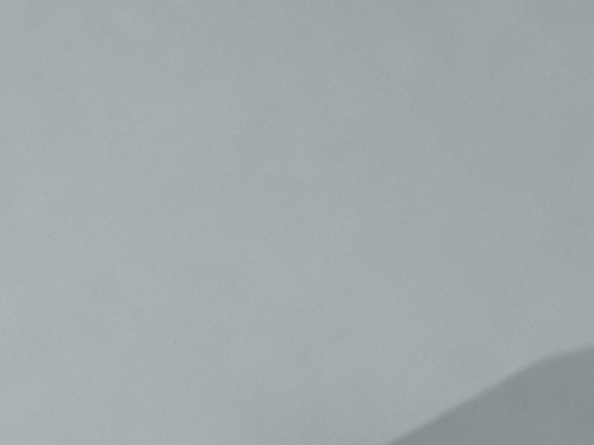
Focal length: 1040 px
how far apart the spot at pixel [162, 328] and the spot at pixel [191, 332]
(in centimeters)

0.6 cm

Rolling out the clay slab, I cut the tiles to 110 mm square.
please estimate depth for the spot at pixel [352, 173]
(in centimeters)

20.4 cm

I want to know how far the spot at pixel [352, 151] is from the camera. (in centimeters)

20.3 cm

